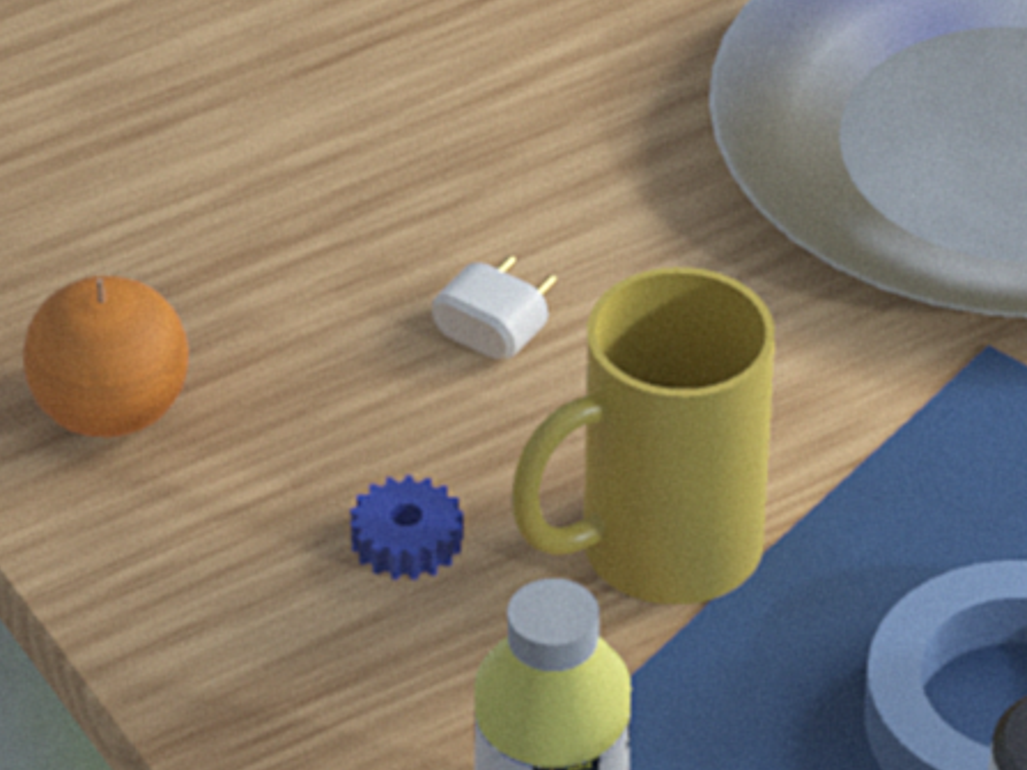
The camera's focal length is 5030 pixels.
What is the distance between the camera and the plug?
Roughly 1.9 m from the viewpoint.
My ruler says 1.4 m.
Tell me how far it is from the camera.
I'll go with the given 1.4 m.
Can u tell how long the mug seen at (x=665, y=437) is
0.1 m.
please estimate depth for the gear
The camera is 1.3 m from the gear.
